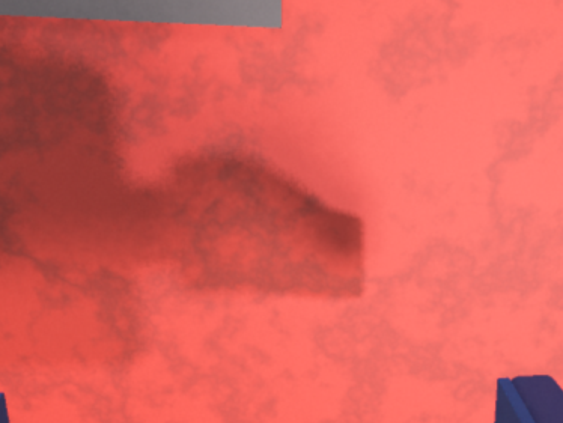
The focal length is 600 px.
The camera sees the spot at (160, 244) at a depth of 172 mm.
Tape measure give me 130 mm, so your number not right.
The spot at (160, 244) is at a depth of 130 mm.
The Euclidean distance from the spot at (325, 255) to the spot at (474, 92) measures 46 mm.
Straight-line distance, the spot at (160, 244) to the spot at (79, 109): 32 mm.
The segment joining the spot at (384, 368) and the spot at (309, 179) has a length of 47 mm.
